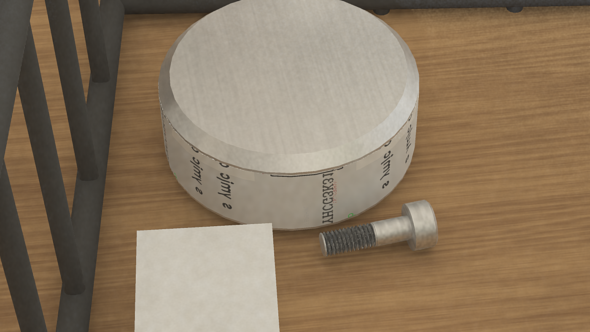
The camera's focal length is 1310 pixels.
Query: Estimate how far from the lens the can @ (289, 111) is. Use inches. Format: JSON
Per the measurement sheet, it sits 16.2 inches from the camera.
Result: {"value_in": 16.2}
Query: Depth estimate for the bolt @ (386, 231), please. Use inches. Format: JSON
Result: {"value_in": 16.1}
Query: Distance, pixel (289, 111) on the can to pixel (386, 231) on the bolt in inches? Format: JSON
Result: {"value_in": 1.9}
